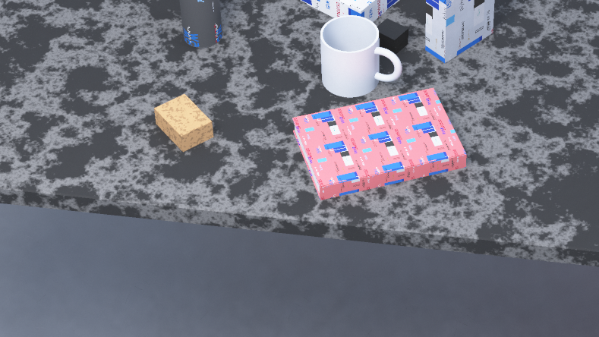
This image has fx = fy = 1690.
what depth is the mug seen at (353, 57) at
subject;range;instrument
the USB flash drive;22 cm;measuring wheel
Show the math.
True size ≈ 9.6 cm
Edges: (321, 57), (395, 54)
Apparent size = sqrt((395 - 321)^2 + (57 - 54)^2) = 74 px
Depth = focal length * true size / apparent size = 1690 * 9.6 / 74 = 219.2 cm
